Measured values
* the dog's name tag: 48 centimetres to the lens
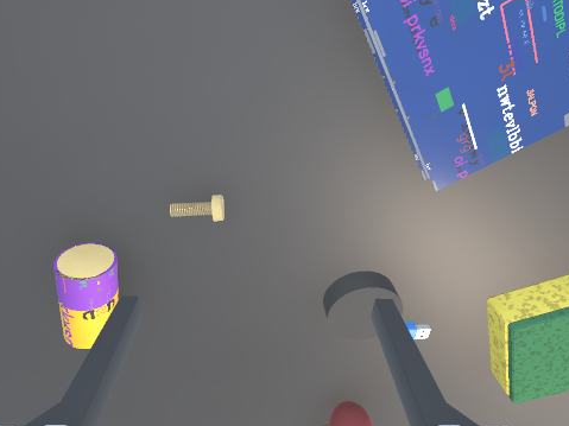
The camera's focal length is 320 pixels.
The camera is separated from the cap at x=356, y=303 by 22.7 centimetres.
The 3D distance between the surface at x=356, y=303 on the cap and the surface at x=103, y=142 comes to 18.7 centimetres.
